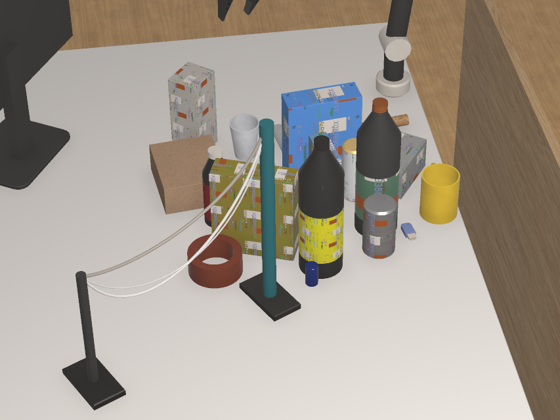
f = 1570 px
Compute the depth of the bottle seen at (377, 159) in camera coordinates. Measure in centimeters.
308 cm
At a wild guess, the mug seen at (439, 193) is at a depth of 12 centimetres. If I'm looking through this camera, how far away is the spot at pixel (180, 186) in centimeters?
324 cm
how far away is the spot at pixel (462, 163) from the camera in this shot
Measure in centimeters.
405 cm
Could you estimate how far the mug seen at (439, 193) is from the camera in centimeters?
319 cm
